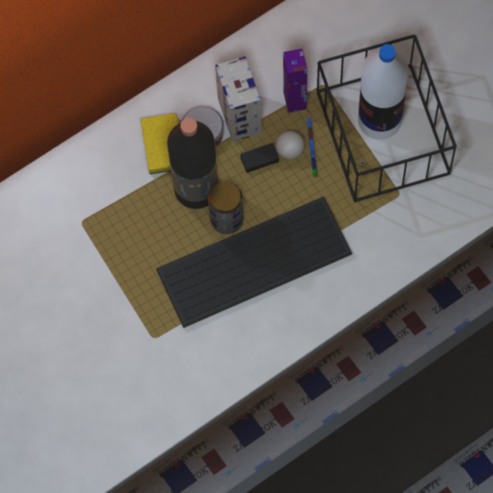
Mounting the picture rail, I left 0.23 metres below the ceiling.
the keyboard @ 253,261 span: 0.35 metres
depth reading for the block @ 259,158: 3.77 metres
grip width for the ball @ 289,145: 0.05 metres
